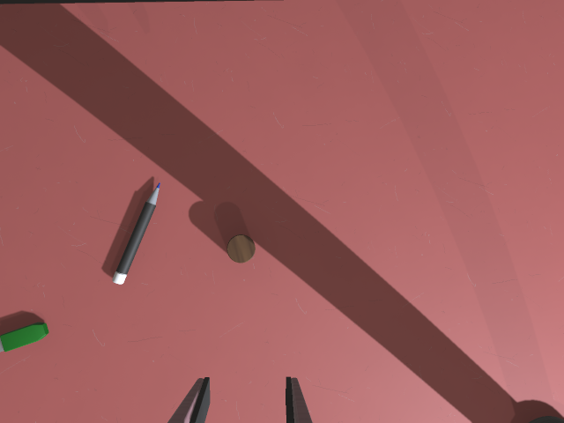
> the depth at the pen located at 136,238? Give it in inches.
11.6 inches.
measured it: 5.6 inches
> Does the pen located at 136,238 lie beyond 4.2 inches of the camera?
Yes.
